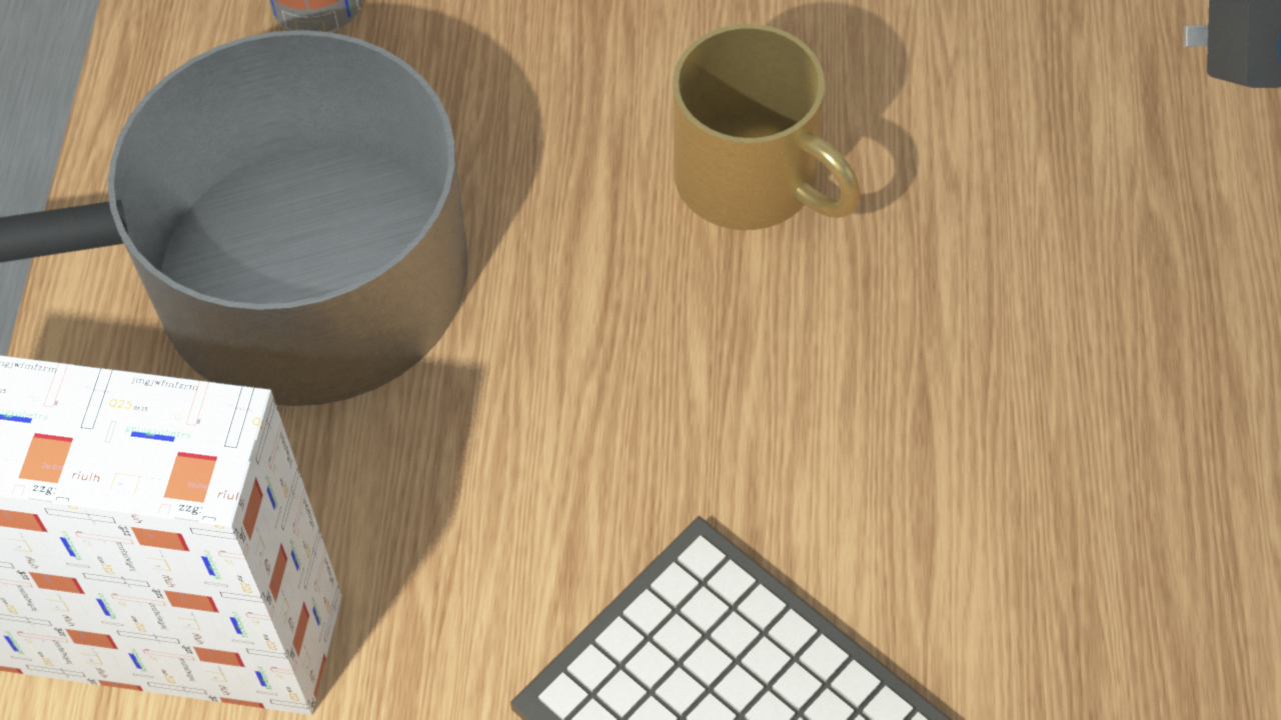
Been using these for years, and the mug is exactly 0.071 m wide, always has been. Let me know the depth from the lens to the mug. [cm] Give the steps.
True span = 7.1 cm (your figure)
Edges: (673, 137), (821, 116)
Span in pixels = √((821 − 673)² + (137 − 116)²) = 149 px
Focal length ≈ 2040 px
Depth = focal length × true span / span in pixels = 2040 × 7.1 / 149 = 97.2 cm
